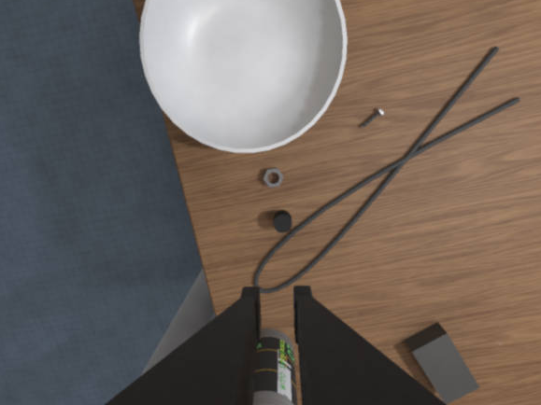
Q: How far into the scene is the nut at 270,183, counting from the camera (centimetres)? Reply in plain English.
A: That's 32.4 centimeters.
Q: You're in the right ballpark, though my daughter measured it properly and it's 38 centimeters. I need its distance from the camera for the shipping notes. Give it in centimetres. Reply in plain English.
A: 38 centimeters.
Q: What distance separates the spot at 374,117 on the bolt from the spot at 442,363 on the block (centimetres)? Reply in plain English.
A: It comes to 28.7 centimeters.
